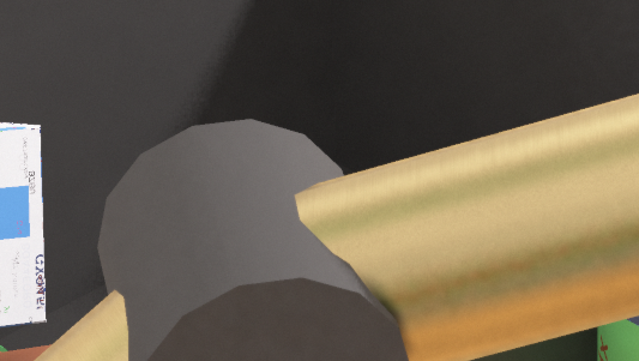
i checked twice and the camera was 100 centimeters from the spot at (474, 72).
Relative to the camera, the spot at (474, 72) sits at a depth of 100 centimeters.
